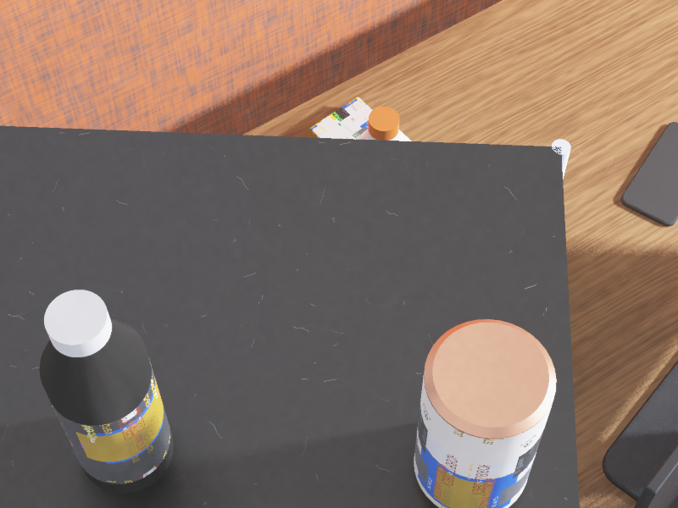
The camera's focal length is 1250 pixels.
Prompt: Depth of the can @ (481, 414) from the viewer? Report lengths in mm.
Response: 612 millimetres

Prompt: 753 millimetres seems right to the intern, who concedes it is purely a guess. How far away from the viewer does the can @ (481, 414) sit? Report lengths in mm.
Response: 612 millimetres

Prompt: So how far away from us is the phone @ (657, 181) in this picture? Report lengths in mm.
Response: 1536 millimetres

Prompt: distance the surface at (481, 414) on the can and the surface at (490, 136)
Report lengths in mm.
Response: 1005 millimetres

